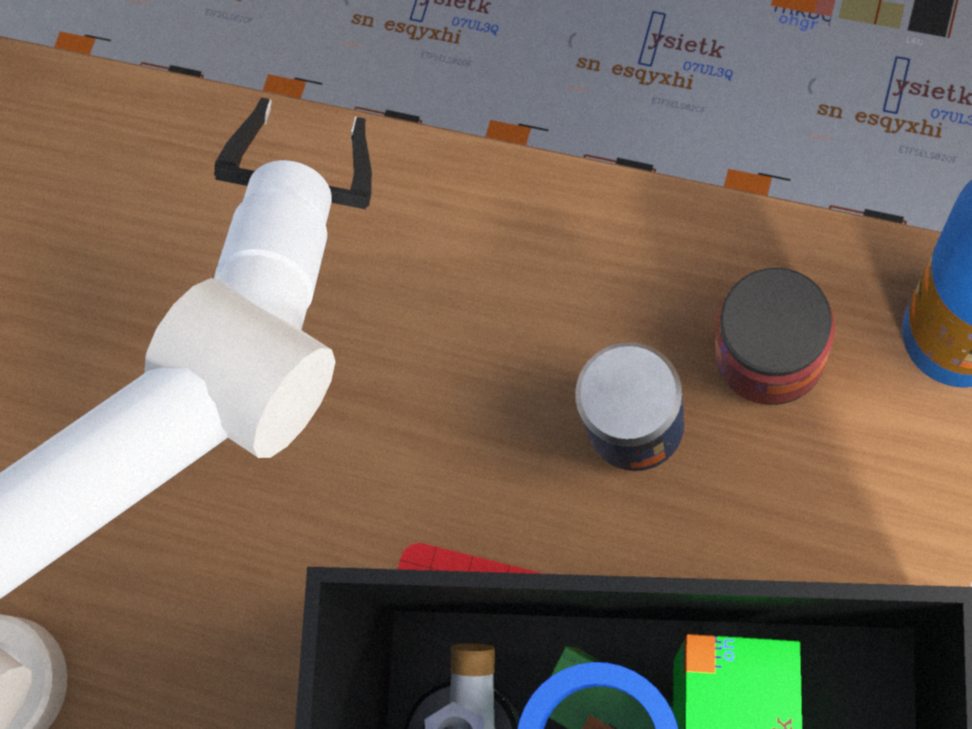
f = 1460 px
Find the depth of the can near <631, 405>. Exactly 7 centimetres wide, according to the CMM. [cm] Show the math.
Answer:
Physical span = 7.0 cm (as stated)
Edges: (581, 419), (681, 394)
Span in pixels = √((681 - 581)² + (419 - 394)²) = 103 px
Depth = focal length × physical span / span in pixels = 1460 × 7.0 / 103 = 99.2 cm
